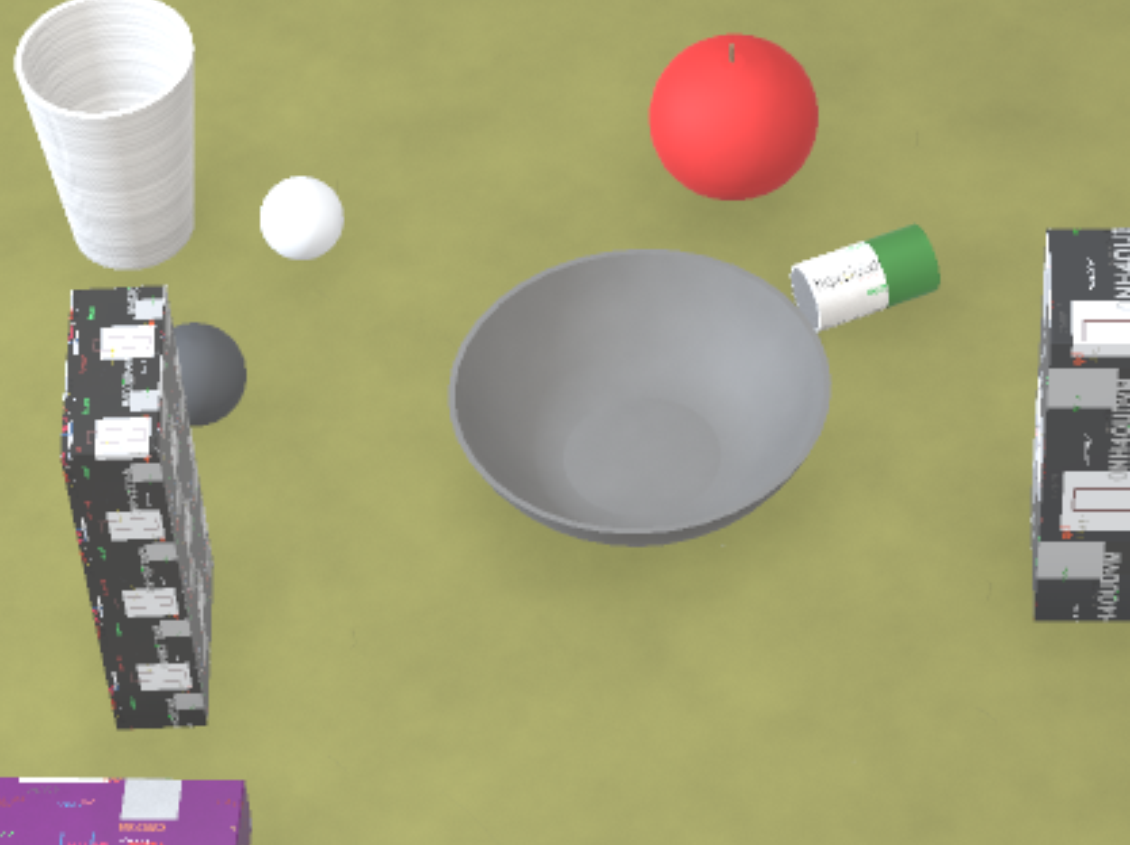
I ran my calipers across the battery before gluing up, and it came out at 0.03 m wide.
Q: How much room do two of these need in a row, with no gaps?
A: 0.06 m
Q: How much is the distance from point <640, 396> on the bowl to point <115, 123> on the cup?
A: Roughly 0.25 m
